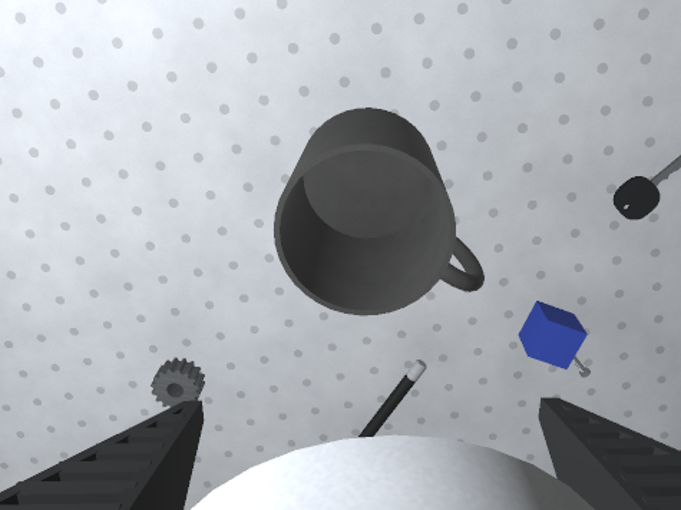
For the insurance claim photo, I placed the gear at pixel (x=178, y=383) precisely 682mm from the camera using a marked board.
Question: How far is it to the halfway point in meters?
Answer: It works out to 0.341 meters.

